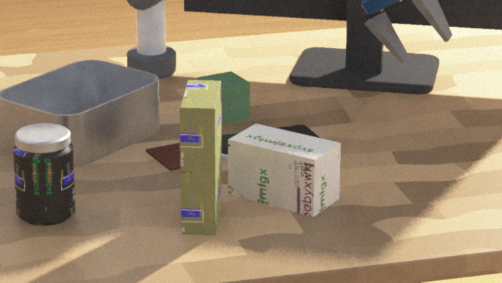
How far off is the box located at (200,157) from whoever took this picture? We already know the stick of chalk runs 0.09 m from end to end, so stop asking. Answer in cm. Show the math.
Physical size ≈ 18.7 cm
Edges: (200, 80), (201, 234)
Apparent size = sqrt((201 - 200)^2 + (234 - 80)^2) = 154 px
Focal length ≈ 1510 px
Depth = focal length * physical size / apparent size = 1510 * 18.7 / 154 = 183.4 cm
